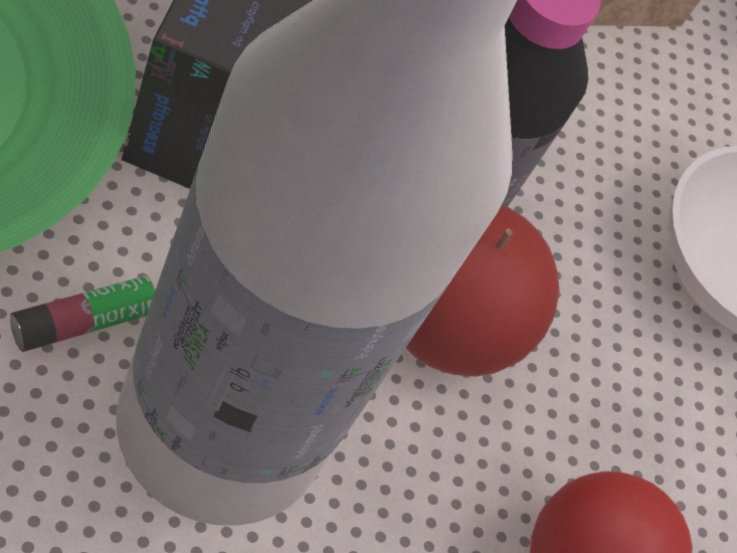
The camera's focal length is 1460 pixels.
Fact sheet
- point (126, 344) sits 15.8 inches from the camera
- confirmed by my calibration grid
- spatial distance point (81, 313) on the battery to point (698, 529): 7.4 inches
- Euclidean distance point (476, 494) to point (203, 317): 5.2 inches
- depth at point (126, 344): 15.8 inches
